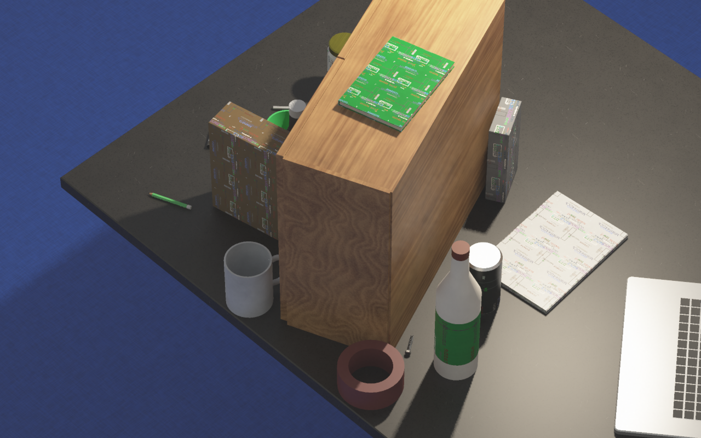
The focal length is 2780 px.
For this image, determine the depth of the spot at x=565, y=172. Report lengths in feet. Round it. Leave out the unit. 17
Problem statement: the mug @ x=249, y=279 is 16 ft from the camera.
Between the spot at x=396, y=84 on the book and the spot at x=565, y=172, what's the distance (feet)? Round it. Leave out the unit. 2
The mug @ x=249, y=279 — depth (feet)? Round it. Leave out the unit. 16
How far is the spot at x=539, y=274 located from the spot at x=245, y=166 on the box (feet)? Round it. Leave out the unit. 2
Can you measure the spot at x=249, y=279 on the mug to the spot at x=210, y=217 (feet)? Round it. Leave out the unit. 1
